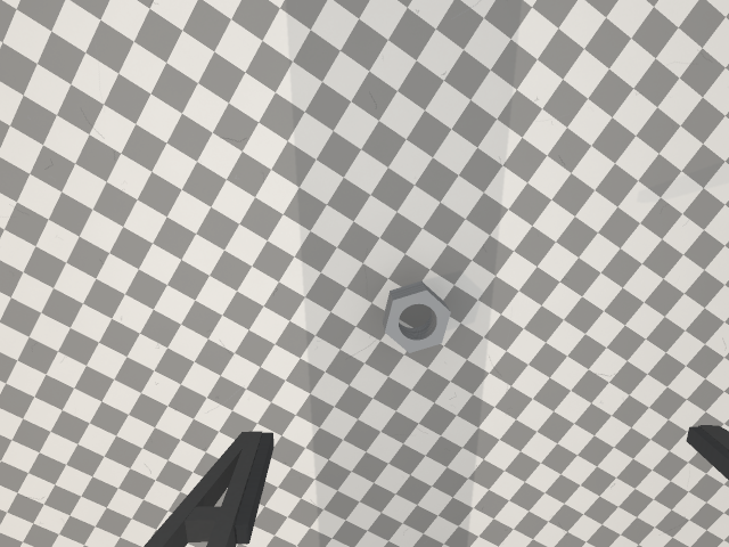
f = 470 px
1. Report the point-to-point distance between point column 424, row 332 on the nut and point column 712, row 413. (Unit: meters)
0.158 m
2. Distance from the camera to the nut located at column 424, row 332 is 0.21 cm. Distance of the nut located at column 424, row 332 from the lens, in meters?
About 0.21 m, going by the photo. Is 0.21 cm a typo?
